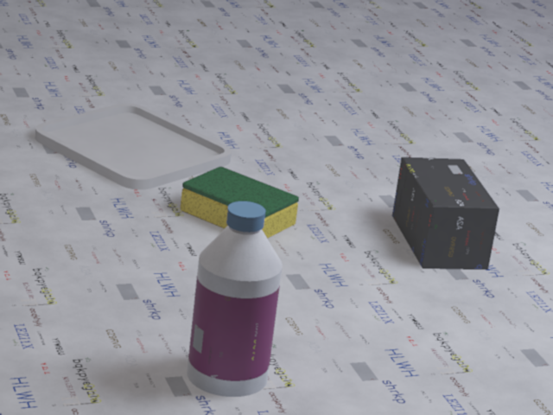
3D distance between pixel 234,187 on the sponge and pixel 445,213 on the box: 0.22m.
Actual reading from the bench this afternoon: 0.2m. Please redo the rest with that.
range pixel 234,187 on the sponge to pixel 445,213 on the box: 0.2m.
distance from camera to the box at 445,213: 1.42m.
